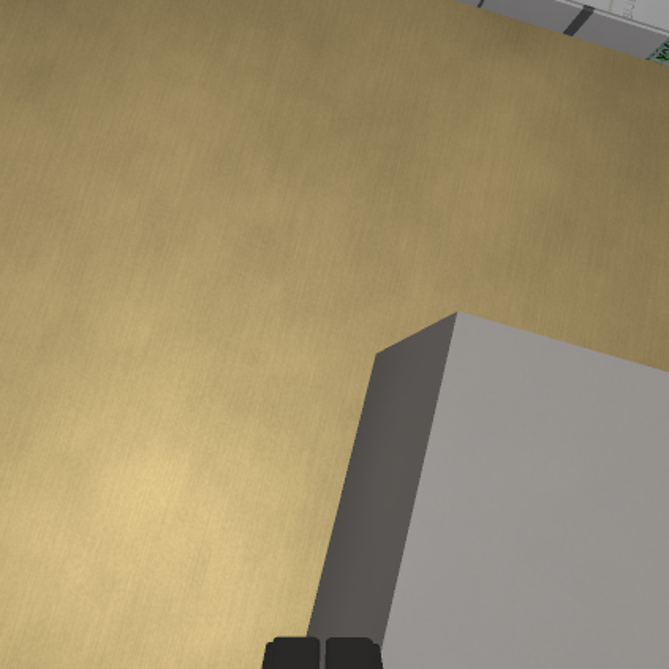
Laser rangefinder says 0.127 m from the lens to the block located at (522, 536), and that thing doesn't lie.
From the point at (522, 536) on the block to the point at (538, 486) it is 0.009 m.
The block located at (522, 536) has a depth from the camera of 0.127 m.
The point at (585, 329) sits 0.215 m from the camera.
